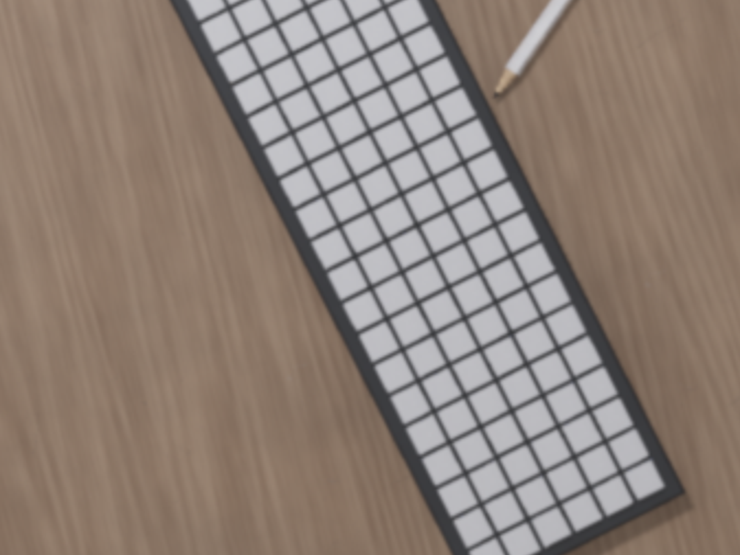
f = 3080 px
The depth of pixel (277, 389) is 1.7m.
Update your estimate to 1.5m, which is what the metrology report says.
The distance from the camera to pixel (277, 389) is 1.5m.
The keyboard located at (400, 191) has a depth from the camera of 1.5m.
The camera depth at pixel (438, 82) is 1.5m.
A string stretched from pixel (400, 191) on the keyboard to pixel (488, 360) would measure 0.1m.
